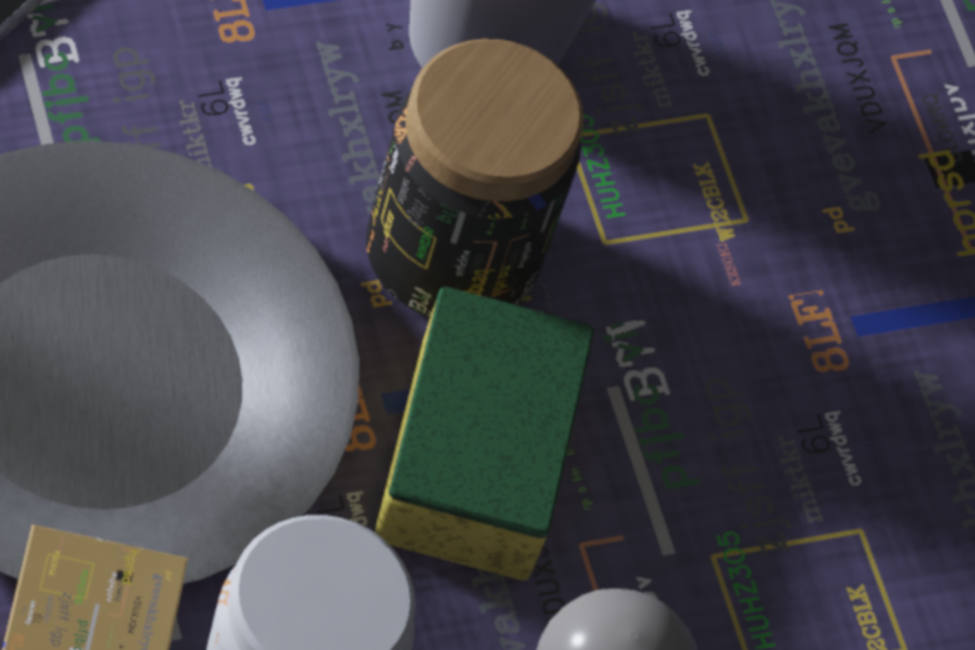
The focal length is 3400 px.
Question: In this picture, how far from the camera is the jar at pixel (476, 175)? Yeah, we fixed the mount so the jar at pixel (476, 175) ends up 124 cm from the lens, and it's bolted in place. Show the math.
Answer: Distance from the camera = 124.0 cm (your figure)
Answer: 124.0 cm
